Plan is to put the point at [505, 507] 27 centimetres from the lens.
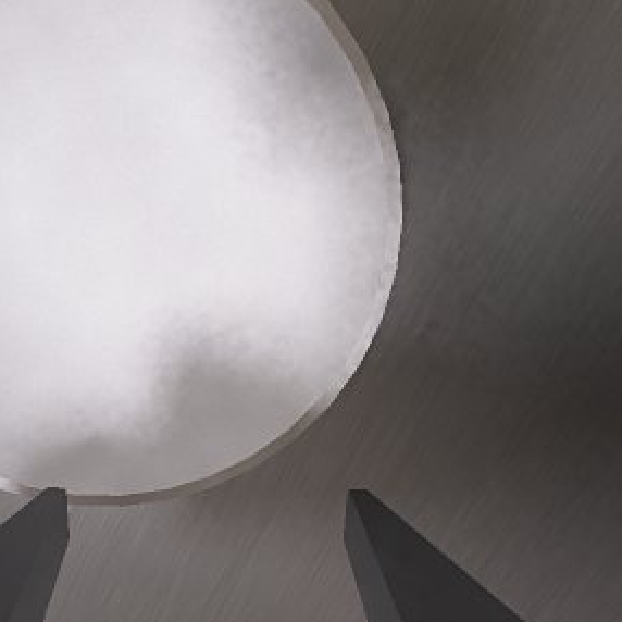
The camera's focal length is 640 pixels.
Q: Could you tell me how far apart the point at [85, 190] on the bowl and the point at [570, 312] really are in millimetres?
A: 147 mm
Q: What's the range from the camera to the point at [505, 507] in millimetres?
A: 222 mm
